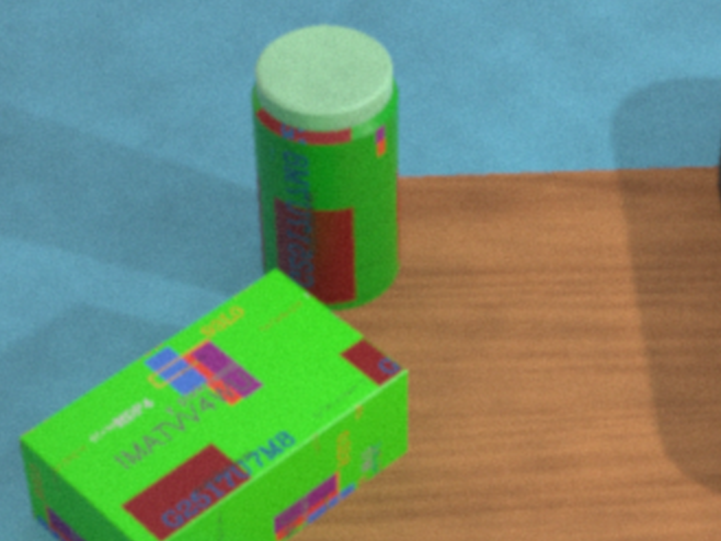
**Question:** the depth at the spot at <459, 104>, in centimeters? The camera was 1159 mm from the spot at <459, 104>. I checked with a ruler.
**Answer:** 115.9 cm

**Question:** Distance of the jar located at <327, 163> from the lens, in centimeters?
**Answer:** about 98.5 cm

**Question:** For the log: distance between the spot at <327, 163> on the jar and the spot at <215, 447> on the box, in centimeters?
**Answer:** about 13.8 cm

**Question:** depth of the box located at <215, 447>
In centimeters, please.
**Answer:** about 93.1 cm

